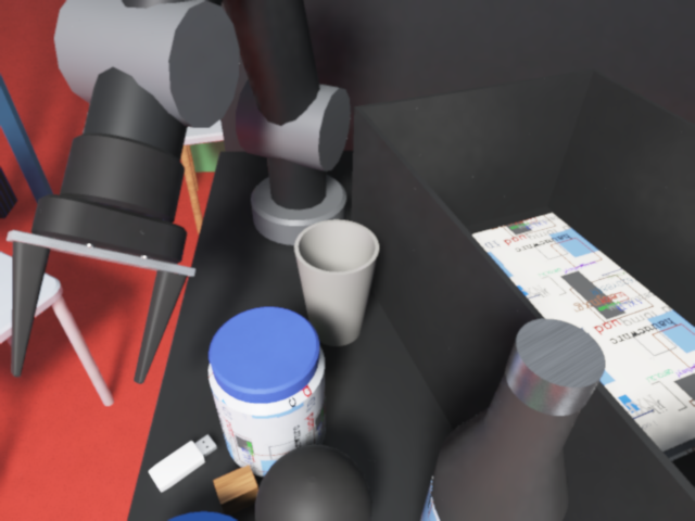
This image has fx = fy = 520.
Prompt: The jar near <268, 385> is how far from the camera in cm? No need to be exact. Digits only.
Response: 31

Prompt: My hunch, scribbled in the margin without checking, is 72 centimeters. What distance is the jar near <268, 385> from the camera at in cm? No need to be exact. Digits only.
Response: 31

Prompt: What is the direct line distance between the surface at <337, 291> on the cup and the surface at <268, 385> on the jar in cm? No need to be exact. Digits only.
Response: 12

